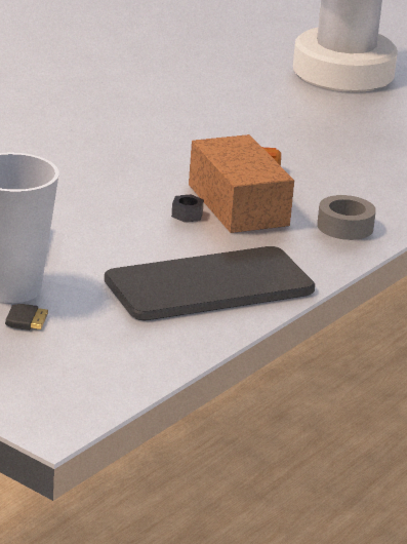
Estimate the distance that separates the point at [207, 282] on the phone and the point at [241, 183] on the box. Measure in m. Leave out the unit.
0.12
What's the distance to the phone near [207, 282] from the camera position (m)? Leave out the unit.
1.49
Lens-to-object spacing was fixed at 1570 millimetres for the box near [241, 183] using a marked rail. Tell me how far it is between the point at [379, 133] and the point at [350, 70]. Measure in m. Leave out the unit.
0.11
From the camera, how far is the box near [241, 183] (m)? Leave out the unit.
1.57
